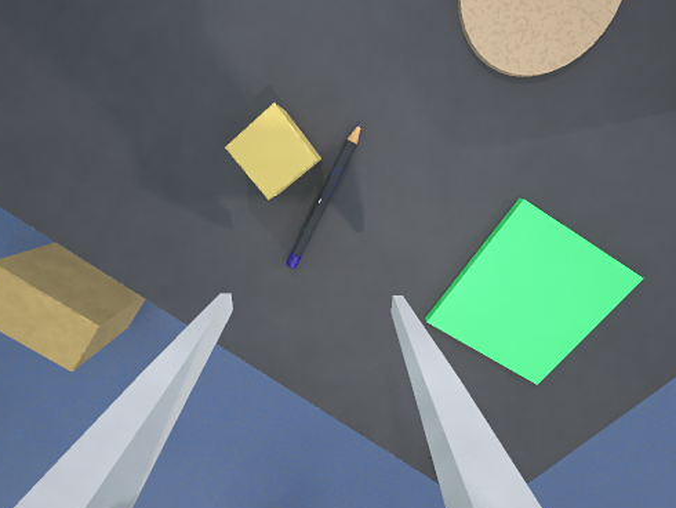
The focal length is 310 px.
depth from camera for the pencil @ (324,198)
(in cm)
about 20.6cm
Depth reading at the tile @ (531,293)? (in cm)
about 22.6cm
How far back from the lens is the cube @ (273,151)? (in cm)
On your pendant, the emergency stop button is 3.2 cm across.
about 17cm
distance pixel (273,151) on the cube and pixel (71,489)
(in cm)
about 15.1cm
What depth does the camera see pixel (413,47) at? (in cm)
about 18.5cm
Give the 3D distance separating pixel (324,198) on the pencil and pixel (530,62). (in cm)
about 14.6cm
